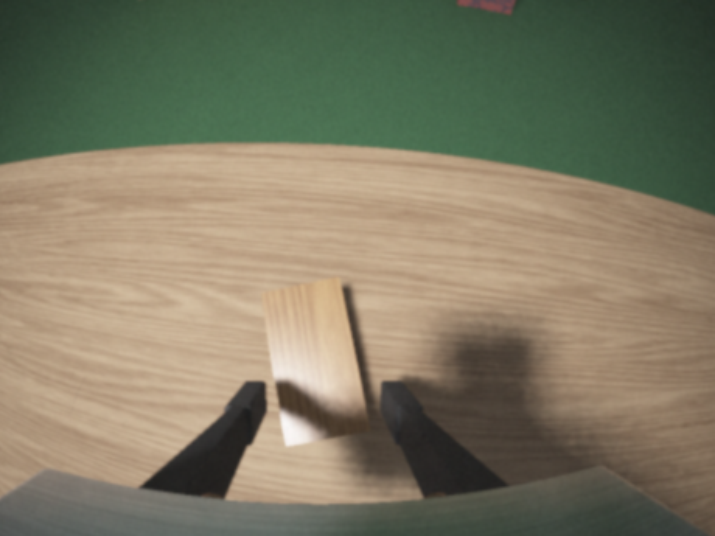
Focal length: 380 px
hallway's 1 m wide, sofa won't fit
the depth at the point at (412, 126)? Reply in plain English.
The point at (412, 126) has a depth from the camera of 1.064 m.
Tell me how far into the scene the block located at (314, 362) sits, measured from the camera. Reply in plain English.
Seen from the camera, the block located at (314, 362) lies at a depth of 0.191 m.
